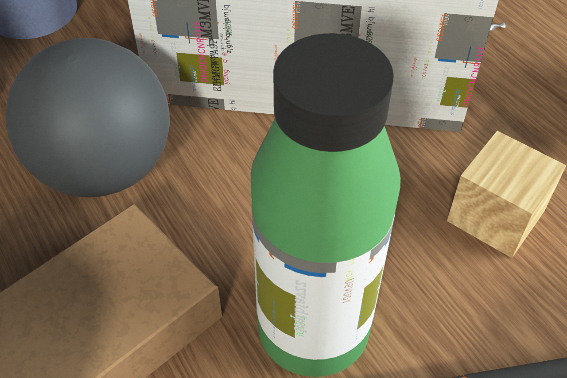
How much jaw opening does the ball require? 64 mm.
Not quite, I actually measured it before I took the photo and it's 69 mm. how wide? 69 mm.
